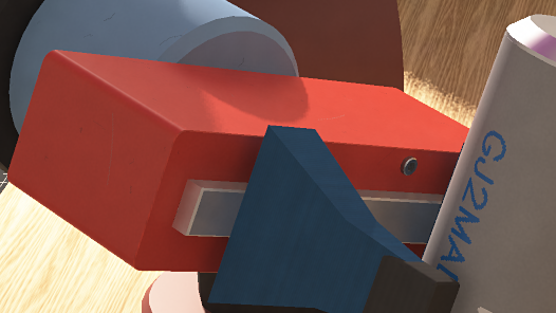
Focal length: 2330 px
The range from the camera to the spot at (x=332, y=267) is 53.1 centimeters.
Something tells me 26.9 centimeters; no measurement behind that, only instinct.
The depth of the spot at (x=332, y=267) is 53.1 centimeters.
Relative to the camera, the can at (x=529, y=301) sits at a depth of 51.3 centimeters.
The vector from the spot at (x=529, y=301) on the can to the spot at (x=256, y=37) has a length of 13 centimeters.
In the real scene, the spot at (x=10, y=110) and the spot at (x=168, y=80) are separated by 7.7 centimeters, point to point.
